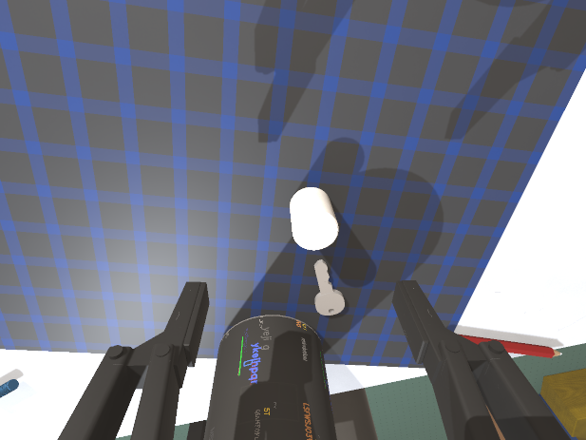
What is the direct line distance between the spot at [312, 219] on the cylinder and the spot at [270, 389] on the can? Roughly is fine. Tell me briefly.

Around 9 cm, point to point.

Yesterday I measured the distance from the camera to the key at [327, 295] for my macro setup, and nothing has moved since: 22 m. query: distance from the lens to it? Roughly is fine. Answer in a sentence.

22 m can't be right. It looks like about 22 cm.

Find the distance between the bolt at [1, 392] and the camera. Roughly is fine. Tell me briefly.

Estimated at 24 cm.

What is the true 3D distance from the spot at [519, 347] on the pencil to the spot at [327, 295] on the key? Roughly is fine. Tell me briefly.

About 16 cm apart.

